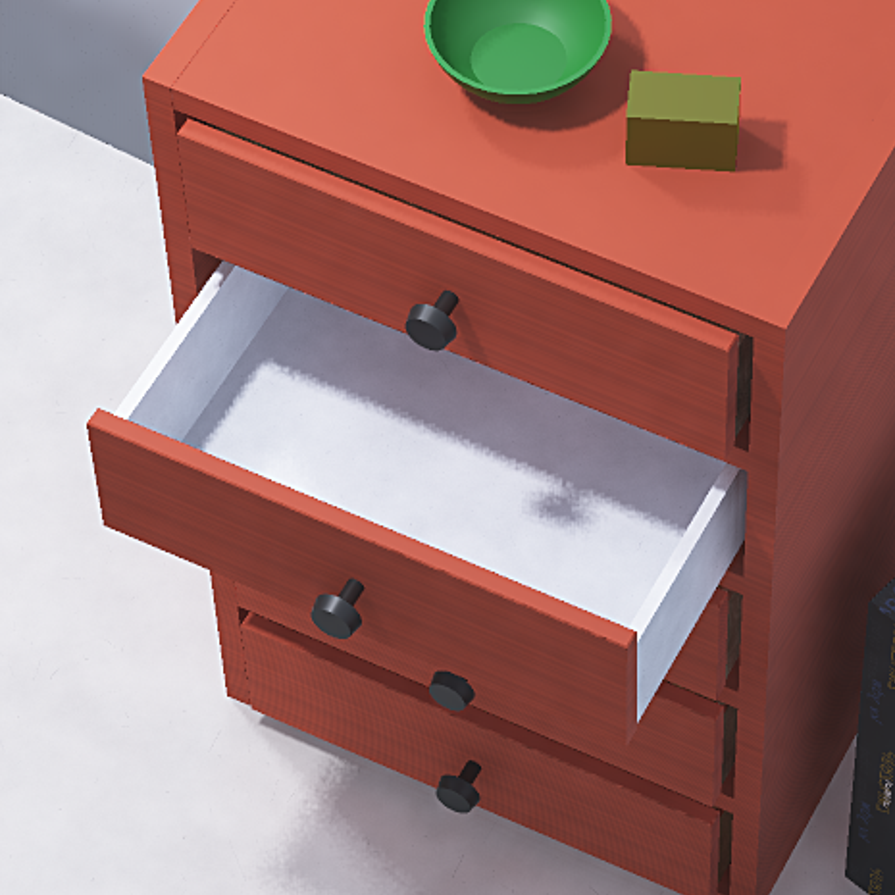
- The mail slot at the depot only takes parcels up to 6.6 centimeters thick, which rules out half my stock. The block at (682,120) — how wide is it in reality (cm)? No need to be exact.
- It measures about 6 centimeters.
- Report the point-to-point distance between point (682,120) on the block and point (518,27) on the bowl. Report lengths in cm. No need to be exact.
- About 13 centimeters apart.
